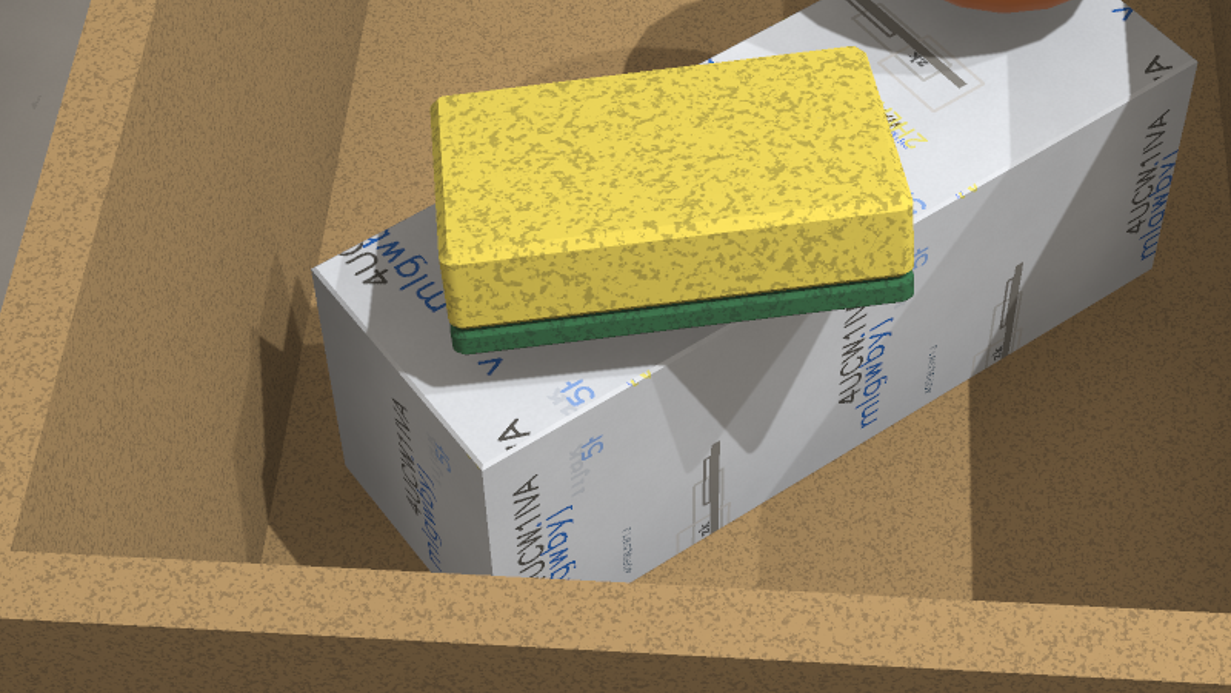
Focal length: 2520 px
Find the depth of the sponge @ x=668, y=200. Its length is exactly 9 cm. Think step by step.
True size = 9.0 cm (given)
Edges: (438, 227), (902, 170)
Apparent size = √((902 - 438)² + (227 - 170)²) = 467 px
Depth = focal length × true size / apparent size = 2520 × 9.0 / 467 = 48.6 cm
